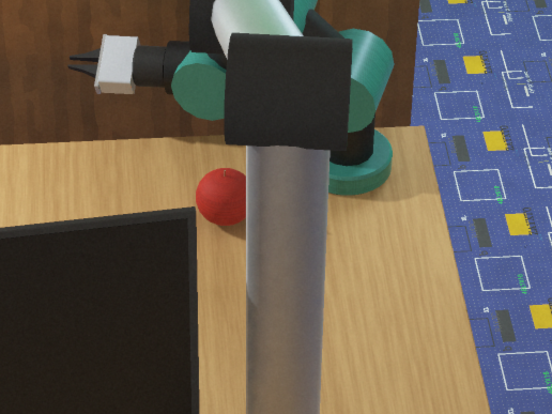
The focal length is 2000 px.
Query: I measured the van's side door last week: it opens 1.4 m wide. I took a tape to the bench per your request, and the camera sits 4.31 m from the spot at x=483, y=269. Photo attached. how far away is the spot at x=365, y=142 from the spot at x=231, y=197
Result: I get 0.24 m.
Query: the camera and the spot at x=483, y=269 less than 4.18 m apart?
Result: no
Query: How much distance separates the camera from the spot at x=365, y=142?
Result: That's 3.05 m.
